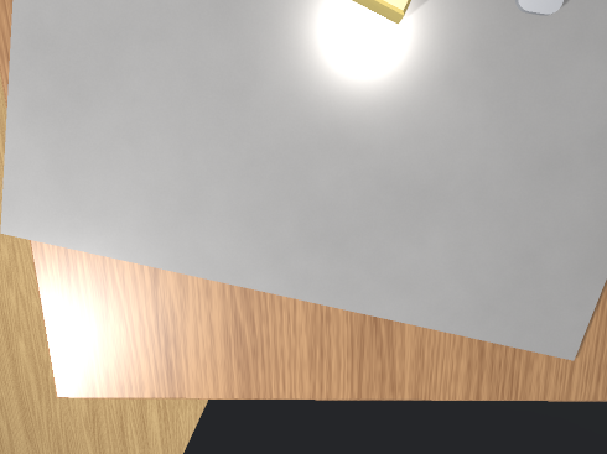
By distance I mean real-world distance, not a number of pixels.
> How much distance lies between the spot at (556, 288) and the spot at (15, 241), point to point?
It comes to 1231 millimeters.
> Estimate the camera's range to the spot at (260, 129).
249 millimeters or so.
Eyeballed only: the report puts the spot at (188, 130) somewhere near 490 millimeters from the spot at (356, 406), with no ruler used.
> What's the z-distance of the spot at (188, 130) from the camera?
The spot at (188, 130) sits about 252 millimeters away.
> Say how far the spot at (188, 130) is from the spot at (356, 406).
Somewhere around 473 millimeters.
